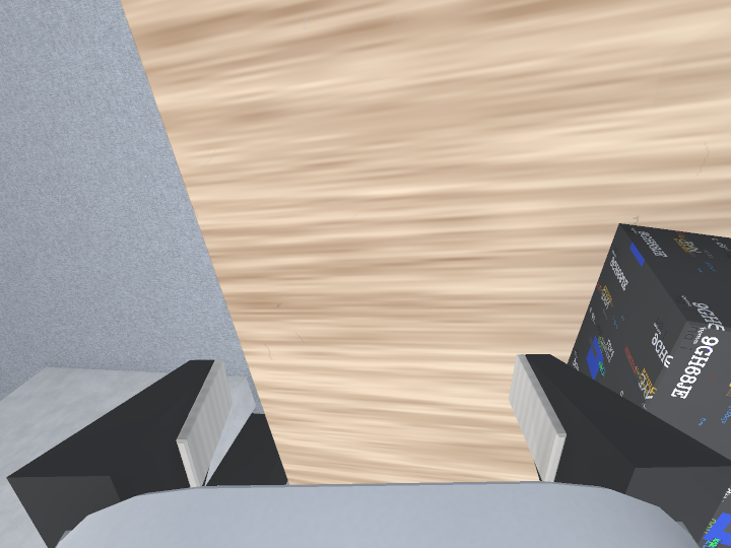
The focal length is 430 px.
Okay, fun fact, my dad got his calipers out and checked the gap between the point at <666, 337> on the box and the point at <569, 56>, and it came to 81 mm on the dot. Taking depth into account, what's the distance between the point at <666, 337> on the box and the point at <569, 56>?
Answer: 81 mm
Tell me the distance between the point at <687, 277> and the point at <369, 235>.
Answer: 99 mm
